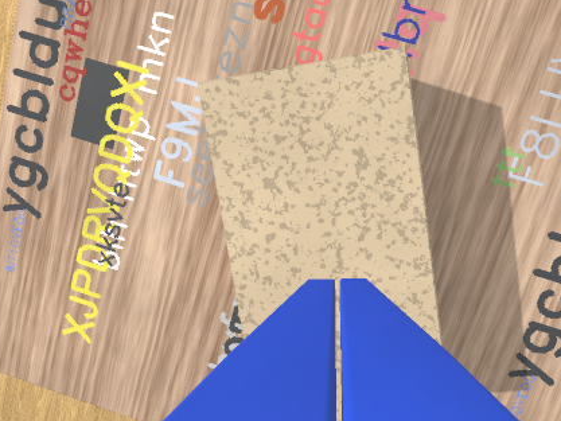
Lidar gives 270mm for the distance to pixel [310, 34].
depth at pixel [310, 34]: 270mm
